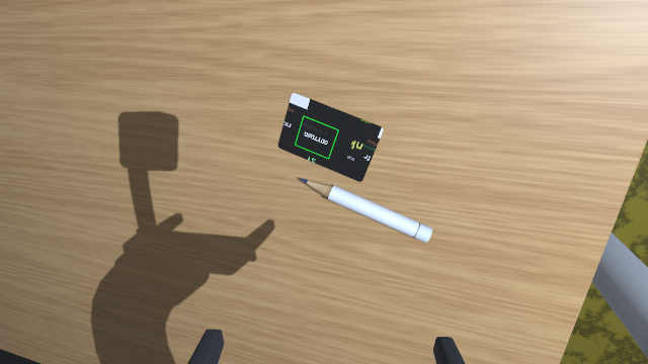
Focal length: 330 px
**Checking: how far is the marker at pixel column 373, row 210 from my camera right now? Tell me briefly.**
0.289 meters or so.

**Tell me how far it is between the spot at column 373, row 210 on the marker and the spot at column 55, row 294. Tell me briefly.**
approx 0.533 meters

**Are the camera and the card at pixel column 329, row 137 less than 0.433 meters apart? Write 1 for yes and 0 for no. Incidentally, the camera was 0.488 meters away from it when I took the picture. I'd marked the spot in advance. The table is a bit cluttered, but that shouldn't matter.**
0

